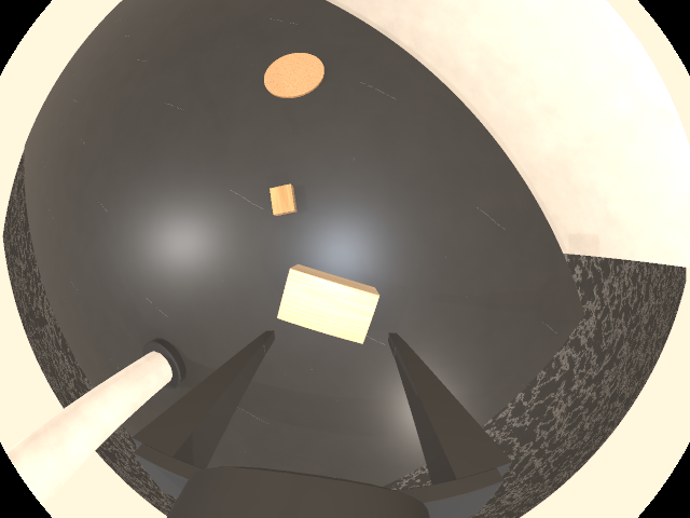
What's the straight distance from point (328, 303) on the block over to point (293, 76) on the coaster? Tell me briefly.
roughly 312 mm
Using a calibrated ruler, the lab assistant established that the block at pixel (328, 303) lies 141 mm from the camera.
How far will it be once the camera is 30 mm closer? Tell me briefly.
It works out to 111 mm.
